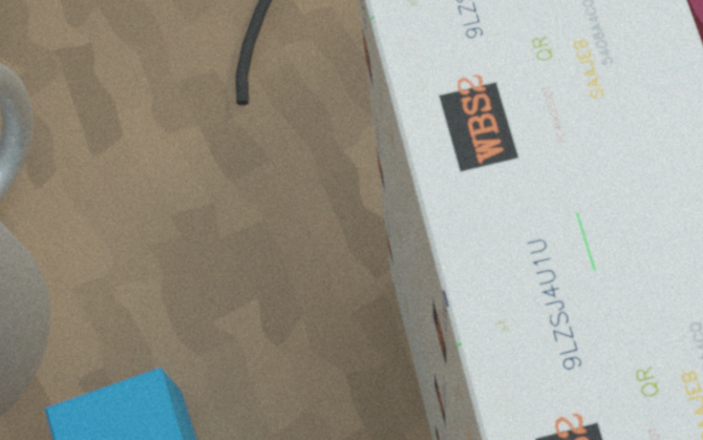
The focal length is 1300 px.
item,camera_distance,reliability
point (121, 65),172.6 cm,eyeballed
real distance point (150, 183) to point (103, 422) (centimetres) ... 10
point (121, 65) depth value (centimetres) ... 48.6
